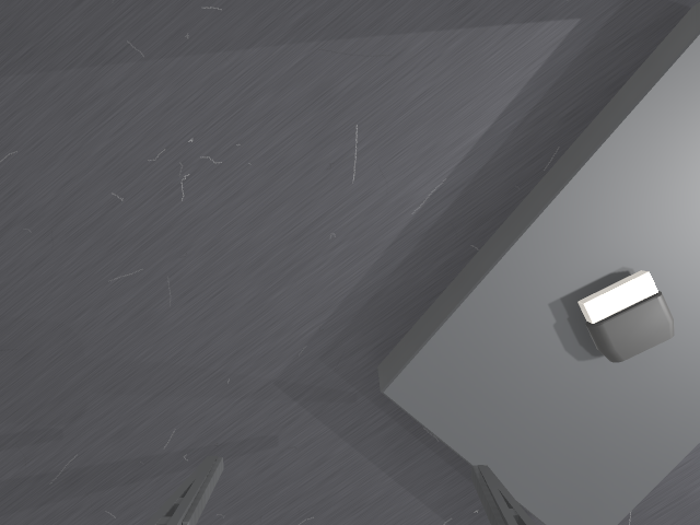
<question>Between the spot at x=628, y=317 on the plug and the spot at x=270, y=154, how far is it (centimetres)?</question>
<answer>roughly 16.3 cm</answer>
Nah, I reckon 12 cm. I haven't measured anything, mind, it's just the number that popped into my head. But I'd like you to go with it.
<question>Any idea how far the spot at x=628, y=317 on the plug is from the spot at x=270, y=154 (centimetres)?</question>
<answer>roughly 16.3 cm</answer>
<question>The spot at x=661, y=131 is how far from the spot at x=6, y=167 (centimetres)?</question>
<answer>roughly 28.3 cm</answer>
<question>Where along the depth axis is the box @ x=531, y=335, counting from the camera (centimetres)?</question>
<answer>roughly 16.8 cm</answer>
